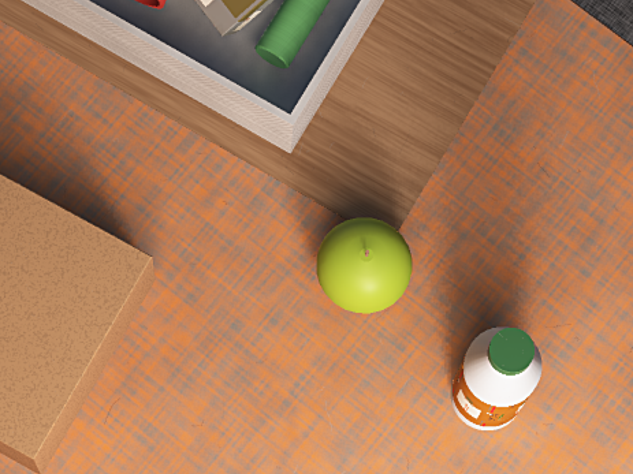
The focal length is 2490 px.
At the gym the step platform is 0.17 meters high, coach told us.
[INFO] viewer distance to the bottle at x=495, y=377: 1.67 meters
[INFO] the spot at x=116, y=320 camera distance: 1.75 meters
